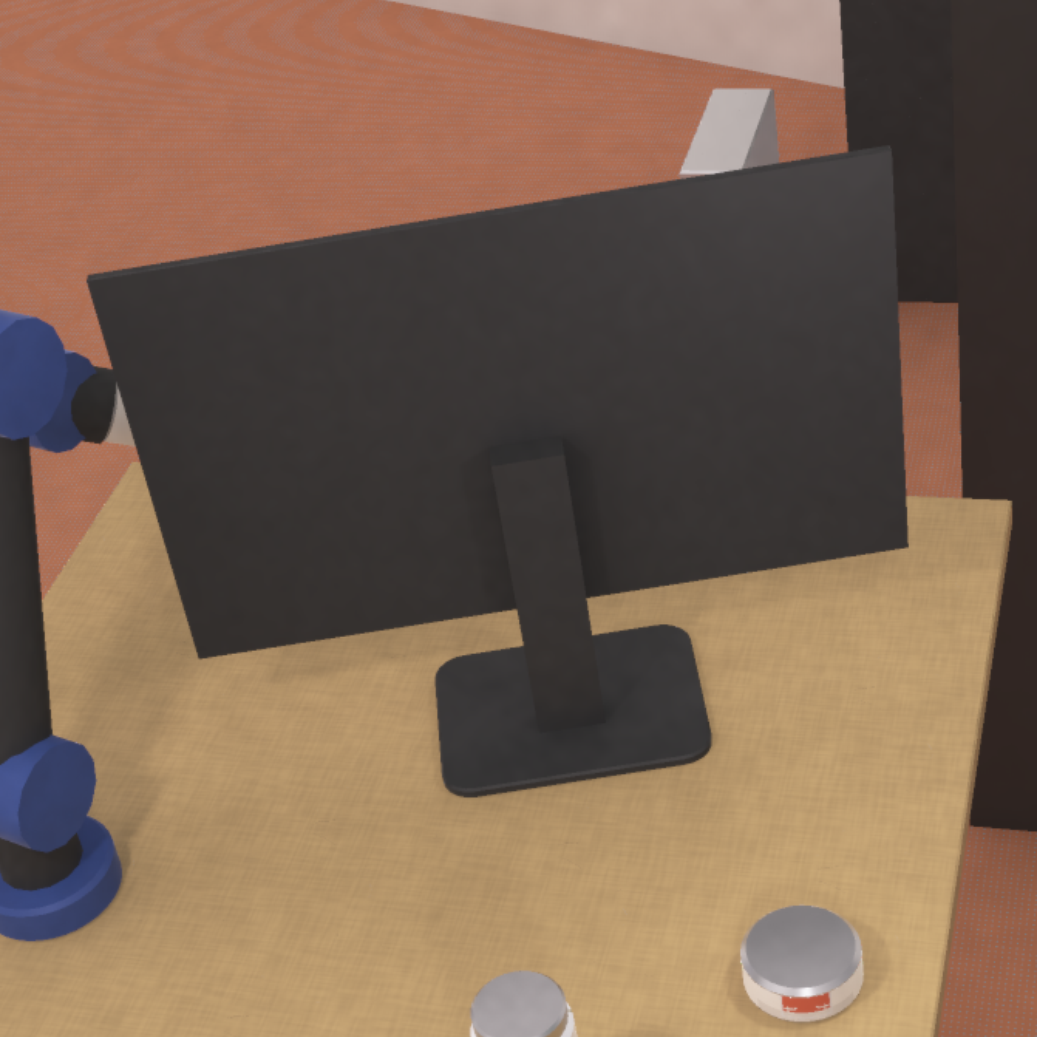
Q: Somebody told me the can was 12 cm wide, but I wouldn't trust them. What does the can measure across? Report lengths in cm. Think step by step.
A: Depth ~ 155.2 cm
Endpoints: (743, 968), (861, 959)
Size in pixels = sqrt((861 - 743)**2 + (968 - 959)**2) = 118 px
Focal length ~ 2230 px
Actual size = depth * size in pixels / focal length = 155.2 * 118 / 2230 = 8.2 cm
